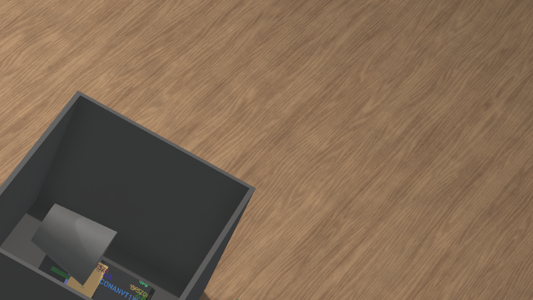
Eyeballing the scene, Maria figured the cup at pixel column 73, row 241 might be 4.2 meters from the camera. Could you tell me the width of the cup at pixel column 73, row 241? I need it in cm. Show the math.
Distance from the camera ~ 327.2 cm
Opposite edges: (43, 221), (100, 259)
Span in the image = sqrt((100 - 43)**2 + (259 - 221)**2) = 69 px
Focal length ~ 2330 px
Physical span = distance from the camera * span in the image / focal length = 327.2 * 69 / 2330 = 9.7 cm
